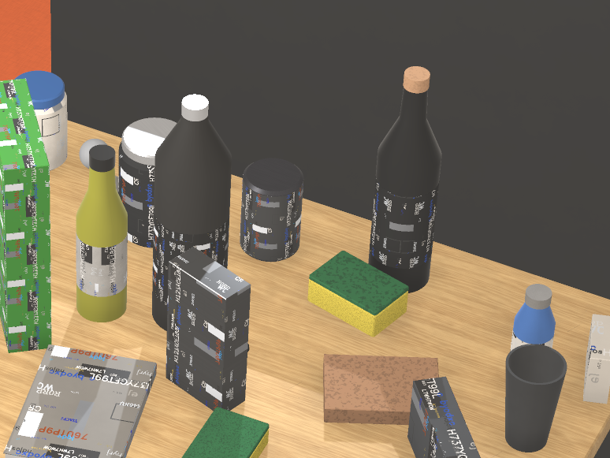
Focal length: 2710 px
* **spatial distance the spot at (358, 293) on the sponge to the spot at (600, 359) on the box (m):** 0.3
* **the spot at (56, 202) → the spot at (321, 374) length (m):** 0.5
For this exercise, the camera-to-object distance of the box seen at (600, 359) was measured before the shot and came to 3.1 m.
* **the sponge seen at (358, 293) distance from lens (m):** 3.2
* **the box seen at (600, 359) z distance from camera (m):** 3.1
